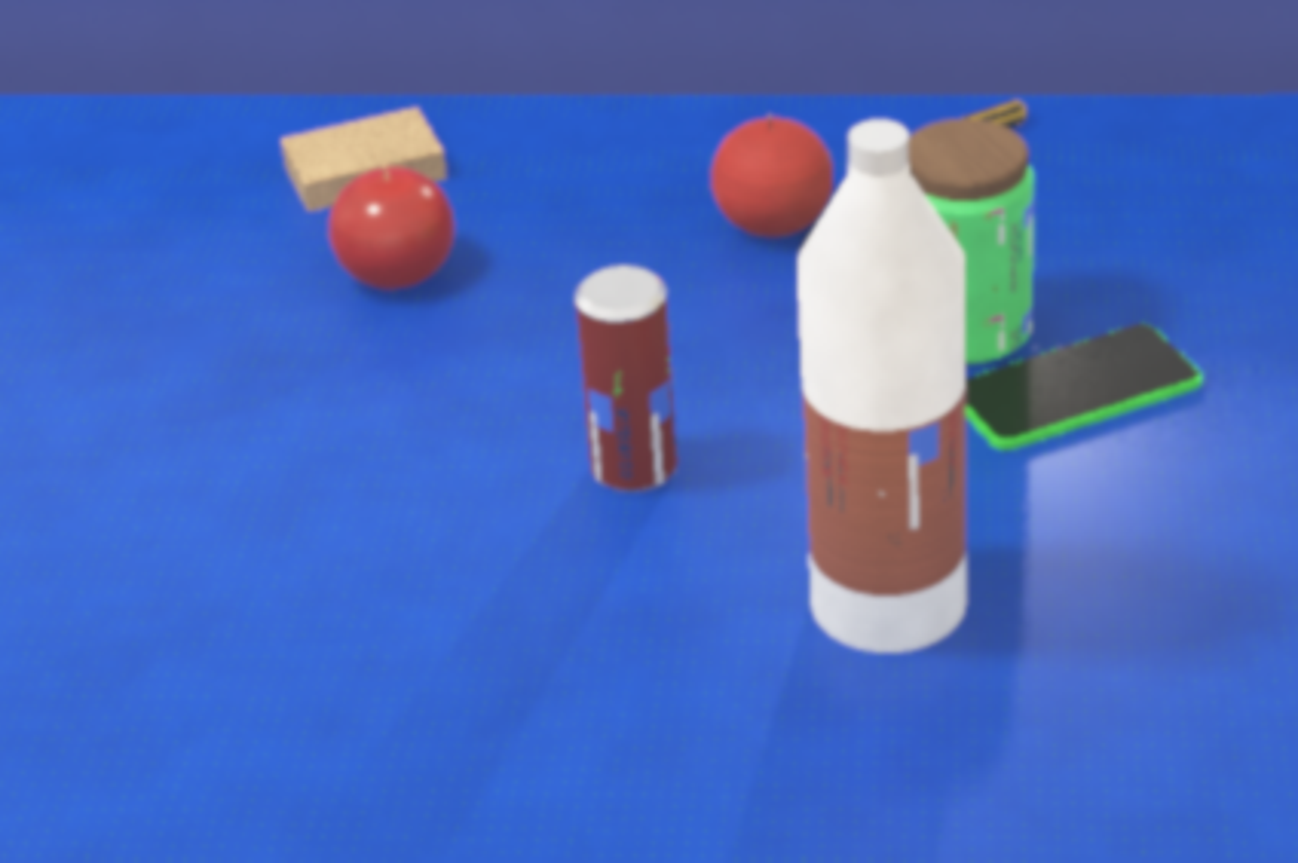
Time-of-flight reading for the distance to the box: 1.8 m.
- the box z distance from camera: 1.8 m
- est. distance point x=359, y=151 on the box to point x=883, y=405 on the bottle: 0.57 m
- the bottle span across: 0.08 m
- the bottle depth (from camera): 1.33 m
